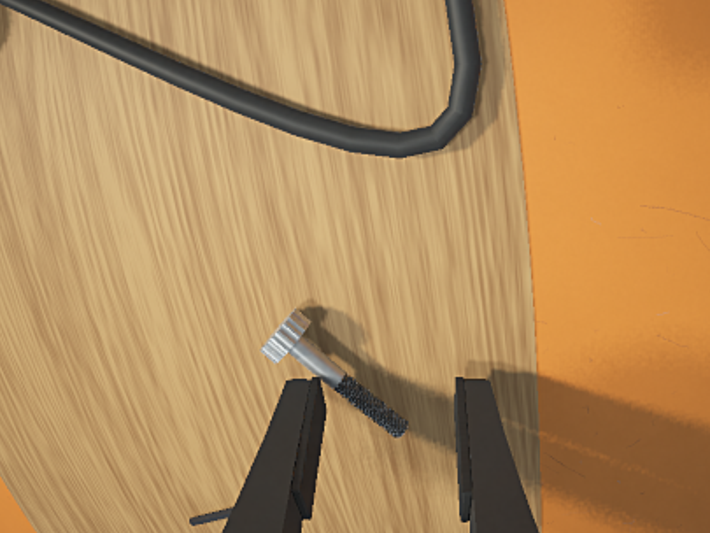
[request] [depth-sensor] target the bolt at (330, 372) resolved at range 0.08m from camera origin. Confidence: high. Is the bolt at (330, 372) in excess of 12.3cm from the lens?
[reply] no
